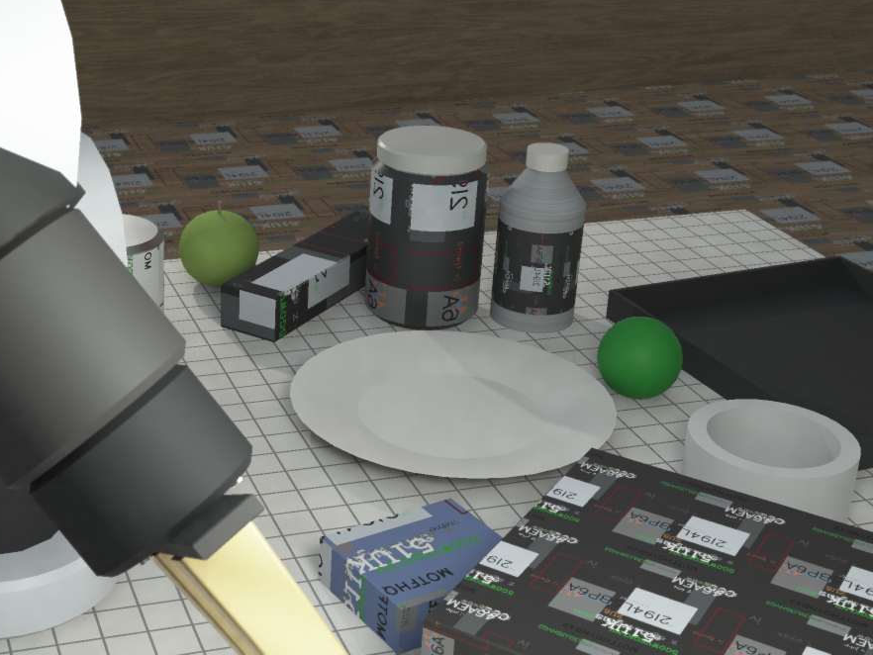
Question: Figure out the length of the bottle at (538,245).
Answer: 142 millimetres

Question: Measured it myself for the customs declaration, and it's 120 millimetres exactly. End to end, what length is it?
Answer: 120 millimetres

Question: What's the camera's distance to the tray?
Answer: 965 millimetres

